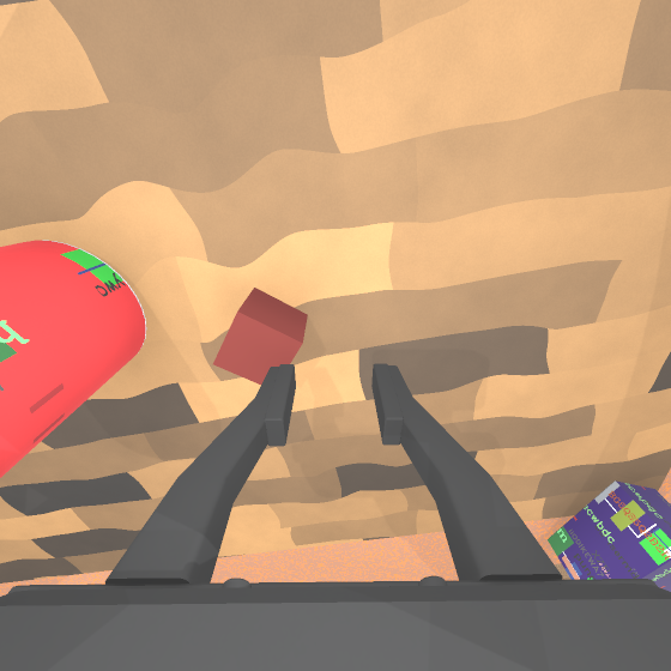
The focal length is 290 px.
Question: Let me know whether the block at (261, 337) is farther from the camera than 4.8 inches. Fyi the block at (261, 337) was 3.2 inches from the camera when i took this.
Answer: no

